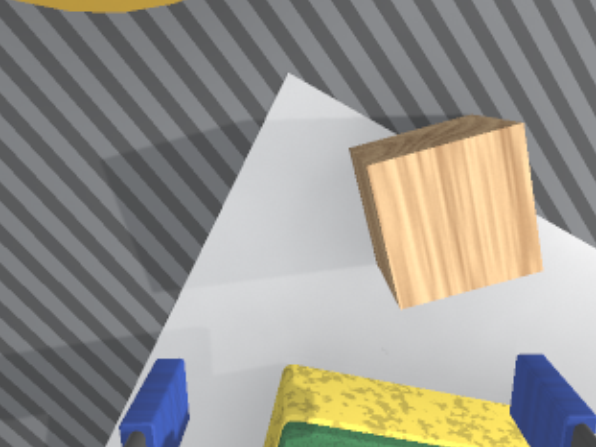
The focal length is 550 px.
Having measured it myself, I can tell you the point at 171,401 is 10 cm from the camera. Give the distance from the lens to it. 10 cm
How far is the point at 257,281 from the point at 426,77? 6.7 cm
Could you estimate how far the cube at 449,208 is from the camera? 11.1 cm
